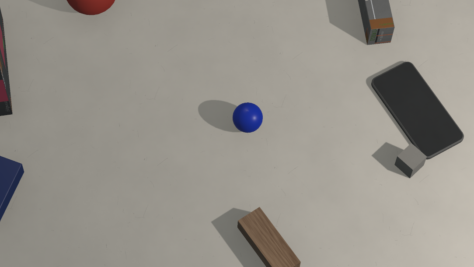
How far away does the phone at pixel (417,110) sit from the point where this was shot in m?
1.9
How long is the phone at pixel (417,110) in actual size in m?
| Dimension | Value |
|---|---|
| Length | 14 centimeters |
0.14
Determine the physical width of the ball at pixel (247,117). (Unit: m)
0.04
